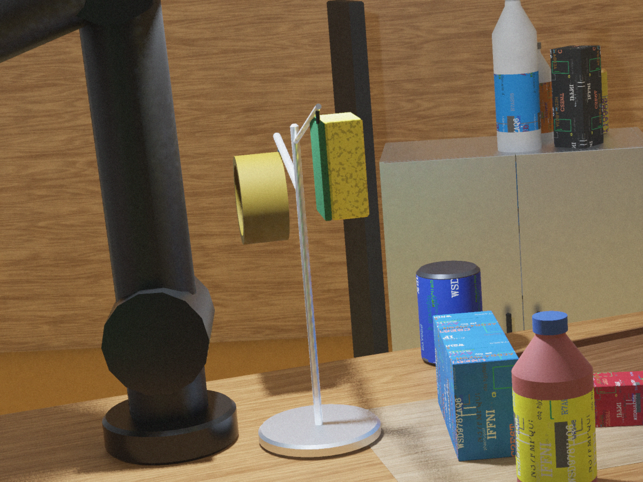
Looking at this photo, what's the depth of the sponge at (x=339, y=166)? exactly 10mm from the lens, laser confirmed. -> About 1176mm, going by the photo. Is 10mm a typo?
